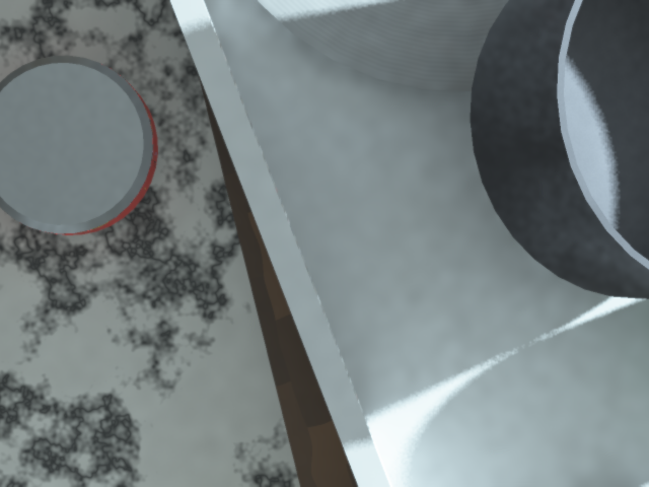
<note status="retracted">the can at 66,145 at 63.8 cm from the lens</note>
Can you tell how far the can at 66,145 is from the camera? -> approximately 86.7 cm
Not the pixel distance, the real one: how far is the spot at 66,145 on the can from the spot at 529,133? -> approximately 23.2 cm
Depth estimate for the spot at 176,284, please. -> approximately 90.1 cm
